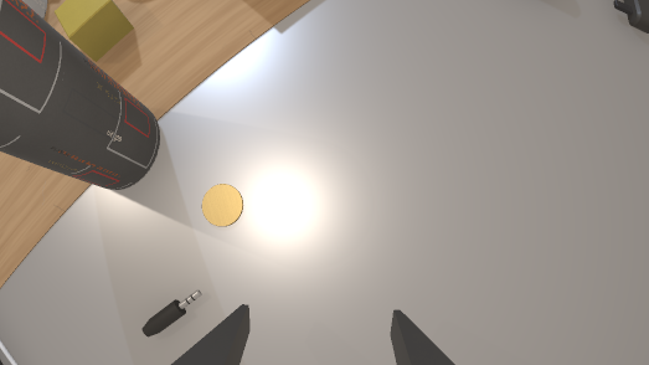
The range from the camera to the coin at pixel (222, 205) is 192mm.
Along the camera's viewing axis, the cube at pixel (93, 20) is 187mm out.
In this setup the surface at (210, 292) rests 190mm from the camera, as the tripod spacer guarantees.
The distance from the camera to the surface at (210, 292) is 190mm.
